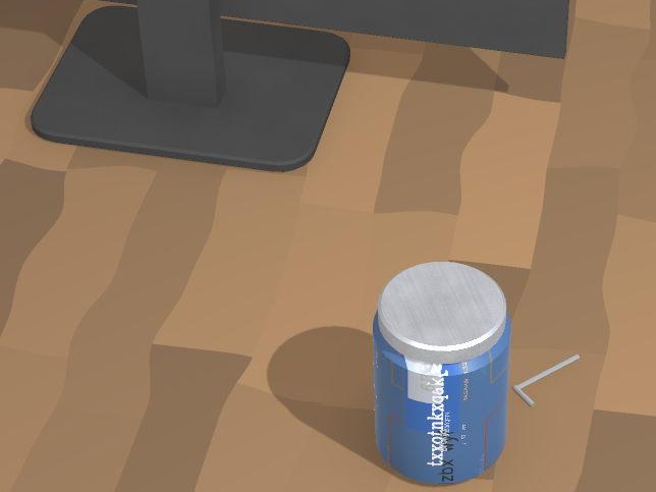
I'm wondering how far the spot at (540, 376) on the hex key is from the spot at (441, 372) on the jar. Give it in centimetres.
15.6 centimeters

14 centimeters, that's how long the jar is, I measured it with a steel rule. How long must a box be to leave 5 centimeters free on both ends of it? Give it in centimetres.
24 centimeters

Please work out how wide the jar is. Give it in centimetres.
8.2 centimeters

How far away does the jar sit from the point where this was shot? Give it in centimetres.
118.1 centimeters

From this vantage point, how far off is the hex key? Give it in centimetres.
132.4 centimeters

